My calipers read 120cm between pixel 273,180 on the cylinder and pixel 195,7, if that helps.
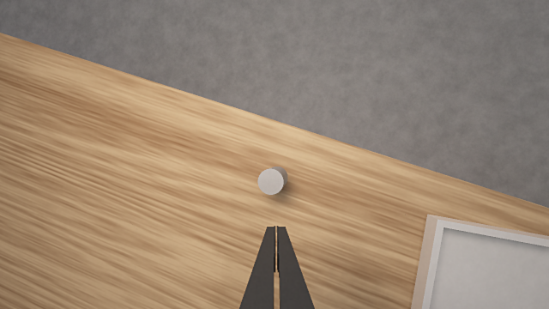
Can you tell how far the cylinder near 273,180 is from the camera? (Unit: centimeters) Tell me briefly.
25.7cm from the camera.
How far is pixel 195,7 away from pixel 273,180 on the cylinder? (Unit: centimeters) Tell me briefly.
Straight line: 120cm.
